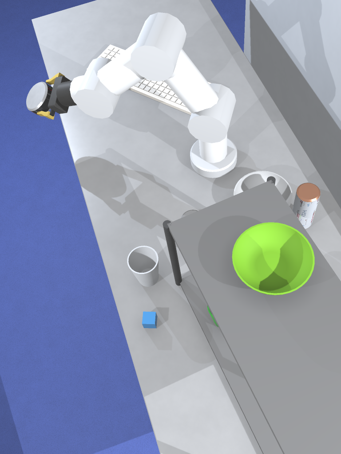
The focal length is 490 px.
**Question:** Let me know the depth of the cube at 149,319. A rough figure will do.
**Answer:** Approx. 111 cm

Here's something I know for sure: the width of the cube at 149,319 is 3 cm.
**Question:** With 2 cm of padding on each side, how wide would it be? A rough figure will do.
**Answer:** 7 cm

